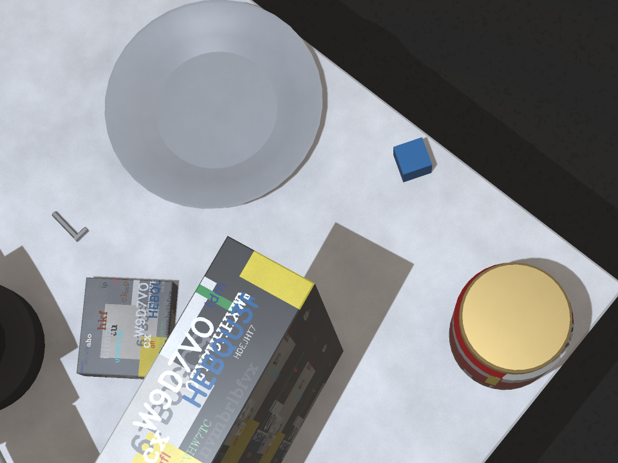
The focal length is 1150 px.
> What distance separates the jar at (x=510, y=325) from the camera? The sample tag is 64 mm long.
821 mm
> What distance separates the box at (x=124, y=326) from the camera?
930 mm
